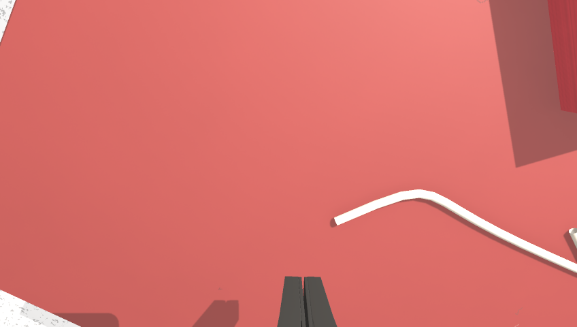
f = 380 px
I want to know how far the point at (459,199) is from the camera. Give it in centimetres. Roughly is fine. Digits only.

22

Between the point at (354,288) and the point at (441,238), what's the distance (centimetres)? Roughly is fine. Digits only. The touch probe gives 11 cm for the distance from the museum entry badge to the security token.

6

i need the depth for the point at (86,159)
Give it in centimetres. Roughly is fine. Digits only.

21

